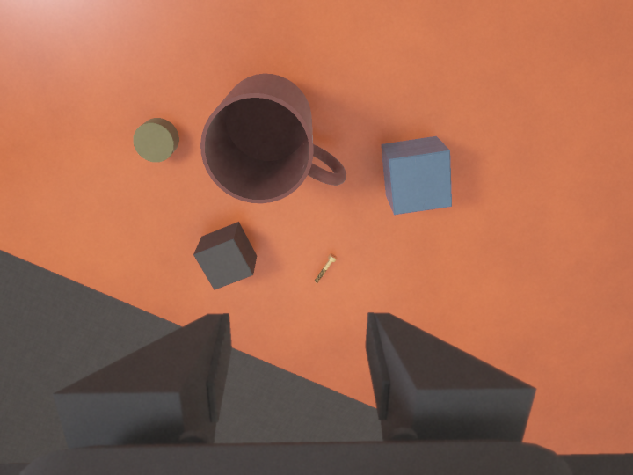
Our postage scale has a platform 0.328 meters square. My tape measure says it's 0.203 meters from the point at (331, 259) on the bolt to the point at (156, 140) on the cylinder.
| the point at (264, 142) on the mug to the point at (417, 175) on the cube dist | 0.144 meters |
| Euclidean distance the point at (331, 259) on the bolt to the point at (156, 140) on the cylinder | 0.203 meters |
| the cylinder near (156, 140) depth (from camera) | 0.442 meters |
